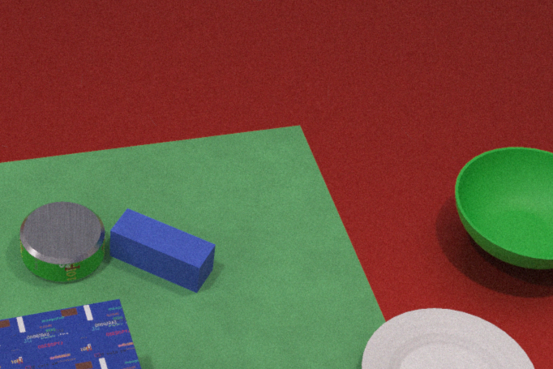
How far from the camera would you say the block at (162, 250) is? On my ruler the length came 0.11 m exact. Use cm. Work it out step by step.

Real span ≈ 11.0 cm (your figure)
Endpoints: (112, 228), (211, 271)
Span in pixels = √((211 − 112)² + (271 − 228)²) = 108 px
Focal length ≈ 1280 px
Distance = focal length × real span / span in pixels = 1280 × 11.0 / 108 = 130.4 cm
